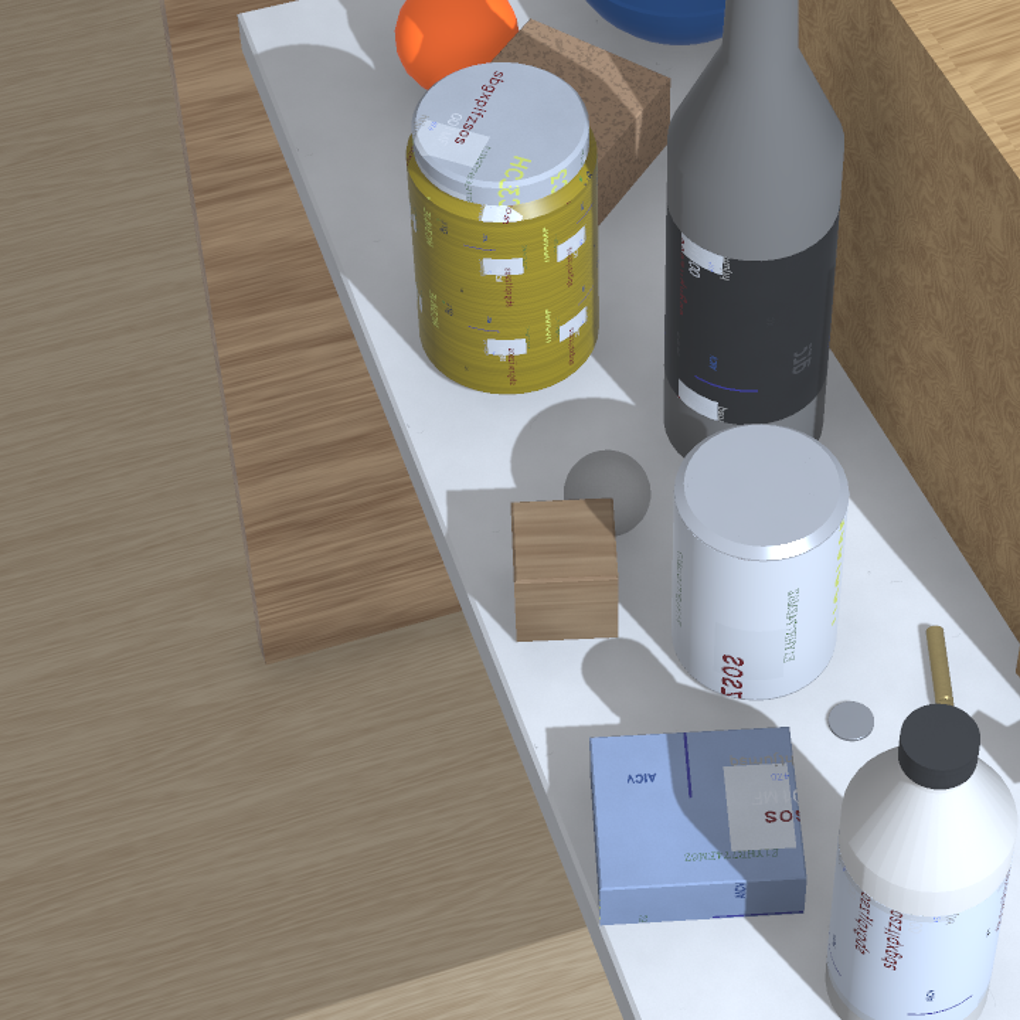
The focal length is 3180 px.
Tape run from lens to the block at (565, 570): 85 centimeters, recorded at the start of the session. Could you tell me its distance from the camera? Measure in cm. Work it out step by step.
Distance from the camera ≈ 85.0 cm (as stated)
No estimate is needed, so the answer is 85.0 cm.
